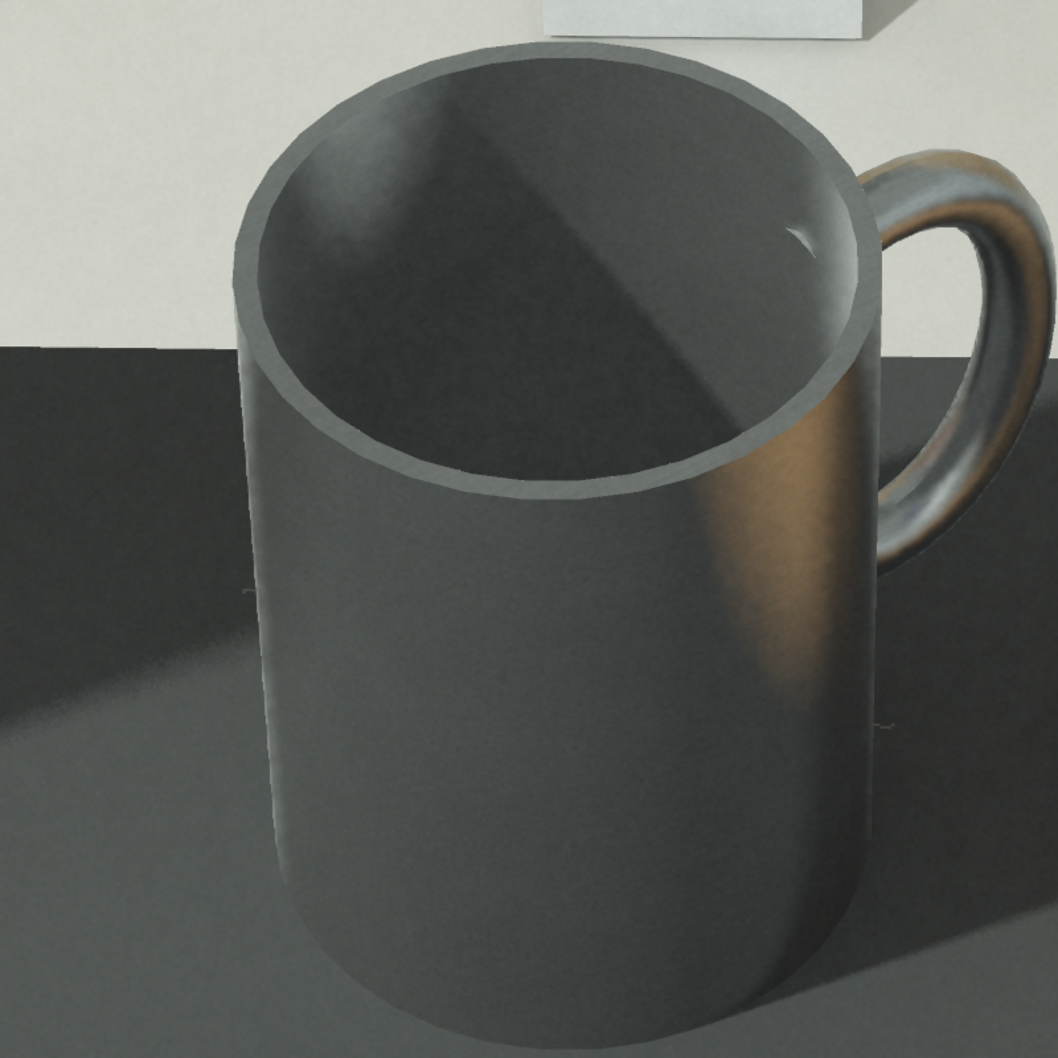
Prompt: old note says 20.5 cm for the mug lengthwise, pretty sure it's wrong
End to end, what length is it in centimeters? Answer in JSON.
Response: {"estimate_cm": 12.9}

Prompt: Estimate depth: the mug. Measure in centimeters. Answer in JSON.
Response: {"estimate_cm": 82.6}

